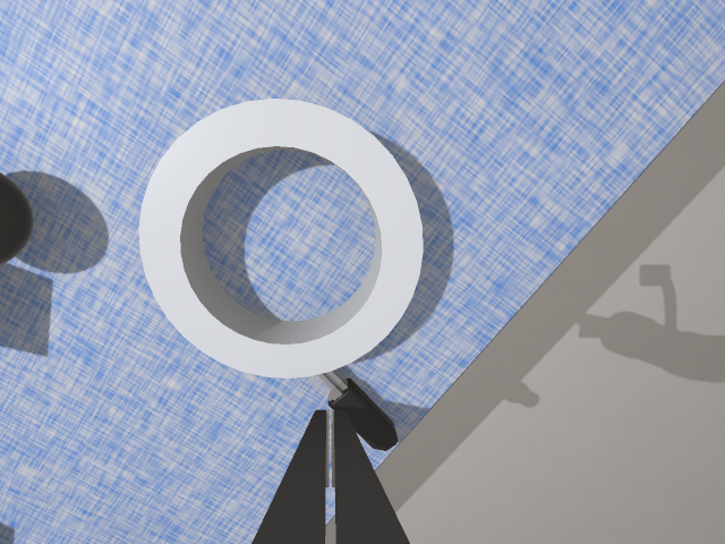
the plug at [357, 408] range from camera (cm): 17.2
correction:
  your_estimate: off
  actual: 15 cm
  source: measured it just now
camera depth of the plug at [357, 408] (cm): 15
